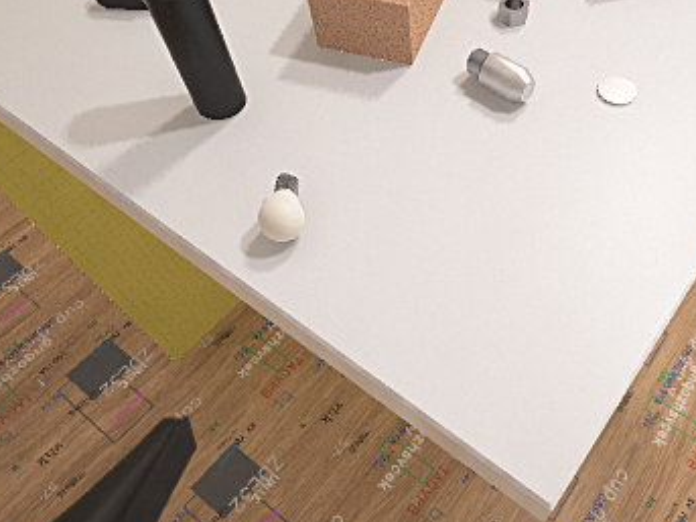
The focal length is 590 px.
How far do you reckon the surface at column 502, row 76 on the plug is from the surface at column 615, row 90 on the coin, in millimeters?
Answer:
74 mm
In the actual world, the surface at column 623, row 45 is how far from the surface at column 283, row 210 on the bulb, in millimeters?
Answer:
250 mm
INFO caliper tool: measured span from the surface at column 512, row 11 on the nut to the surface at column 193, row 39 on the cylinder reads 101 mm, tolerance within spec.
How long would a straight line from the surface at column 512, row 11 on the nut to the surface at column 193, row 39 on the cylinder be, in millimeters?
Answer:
101 mm
